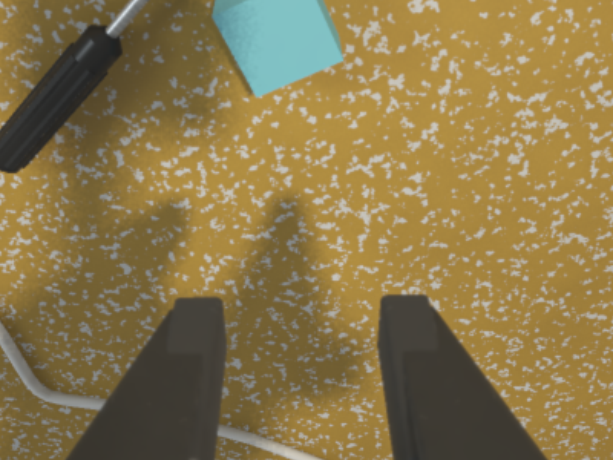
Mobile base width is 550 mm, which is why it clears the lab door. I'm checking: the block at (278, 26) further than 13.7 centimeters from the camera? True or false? true
